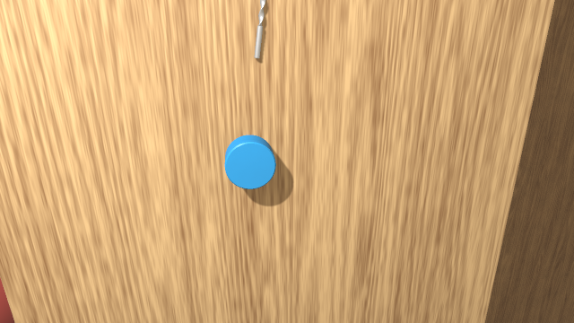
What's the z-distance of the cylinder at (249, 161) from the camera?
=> In camera coordinates, the cylinder at (249, 161) has a depth of 34.7 cm.
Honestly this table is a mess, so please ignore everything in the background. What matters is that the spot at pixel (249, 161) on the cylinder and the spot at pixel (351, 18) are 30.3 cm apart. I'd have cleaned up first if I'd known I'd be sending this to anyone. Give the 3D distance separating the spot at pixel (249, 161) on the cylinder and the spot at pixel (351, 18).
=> From the spot at pixel (249, 161) on the cylinder to the spot at pixel (351, 18) it is 30.3 cm.
